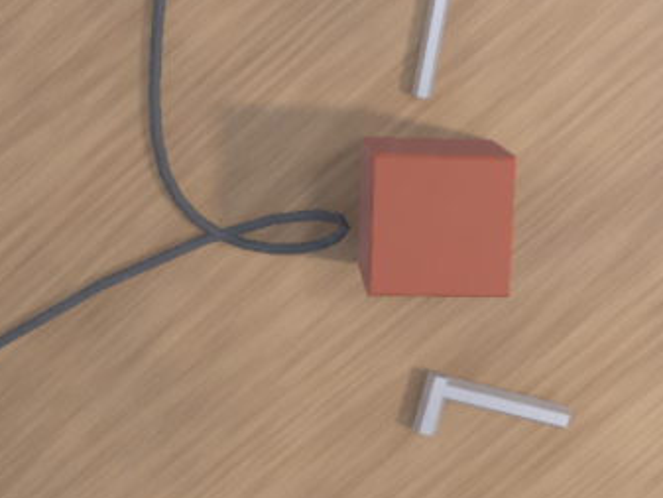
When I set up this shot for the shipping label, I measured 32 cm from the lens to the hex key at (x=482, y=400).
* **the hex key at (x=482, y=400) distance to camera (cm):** 32
